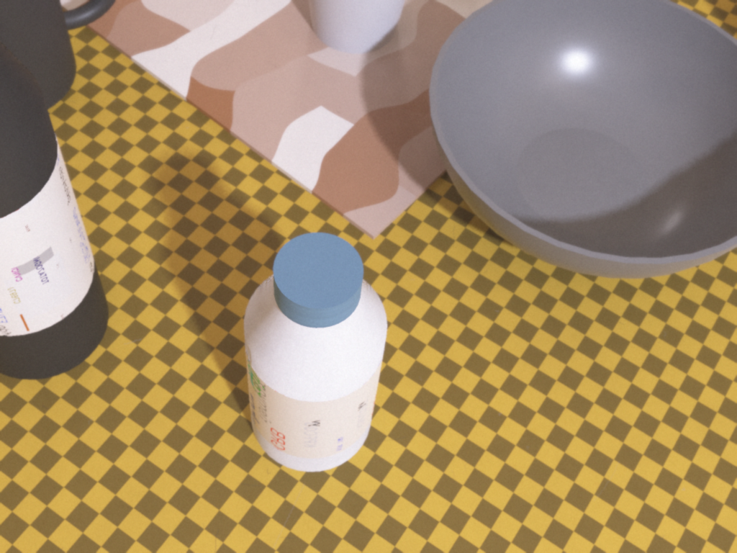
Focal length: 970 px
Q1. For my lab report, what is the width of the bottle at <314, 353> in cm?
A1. roughly 4.9 cm

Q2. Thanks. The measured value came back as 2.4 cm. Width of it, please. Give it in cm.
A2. 2.4 cm

